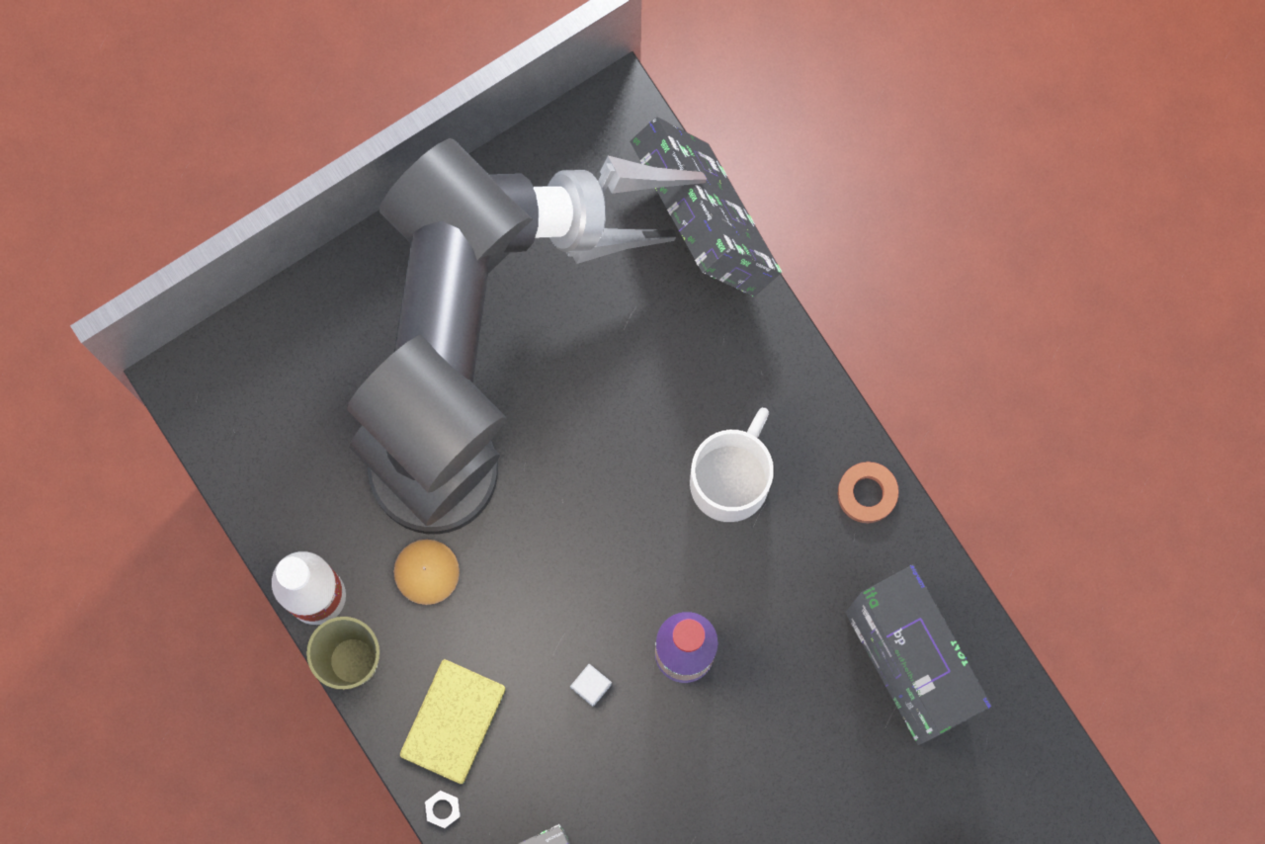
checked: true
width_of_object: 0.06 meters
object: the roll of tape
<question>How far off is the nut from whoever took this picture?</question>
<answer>3.09 meters</answer>
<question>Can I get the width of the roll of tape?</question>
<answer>0.06 meters</answer>
